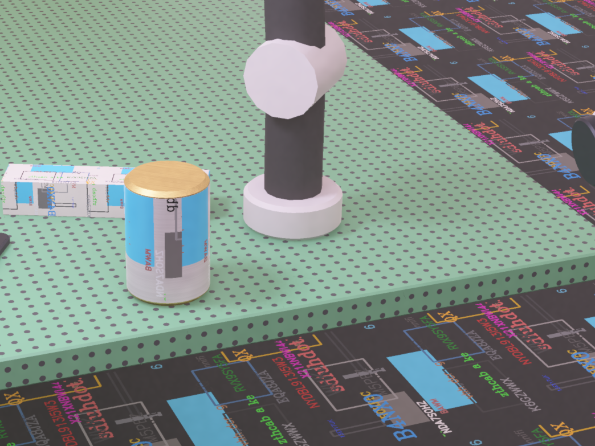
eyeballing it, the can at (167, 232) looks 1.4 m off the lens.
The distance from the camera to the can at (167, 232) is 1.36 m.
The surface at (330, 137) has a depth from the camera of 1.75 m.
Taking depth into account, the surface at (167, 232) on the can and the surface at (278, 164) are 0.18 m apart.
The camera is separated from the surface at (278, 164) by 1.5 m.
